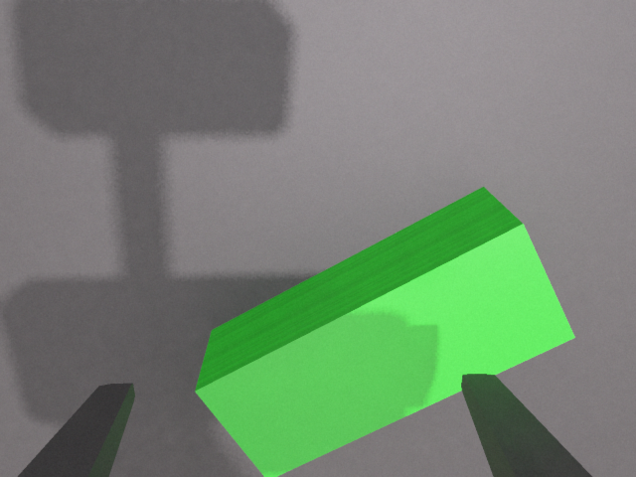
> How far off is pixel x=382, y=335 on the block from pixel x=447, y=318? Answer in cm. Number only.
1.9
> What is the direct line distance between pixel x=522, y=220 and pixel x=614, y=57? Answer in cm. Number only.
5.4
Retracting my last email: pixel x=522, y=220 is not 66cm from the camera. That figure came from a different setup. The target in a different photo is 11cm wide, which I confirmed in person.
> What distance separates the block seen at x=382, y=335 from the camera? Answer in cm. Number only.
15.3
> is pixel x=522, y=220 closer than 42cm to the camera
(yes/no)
yes
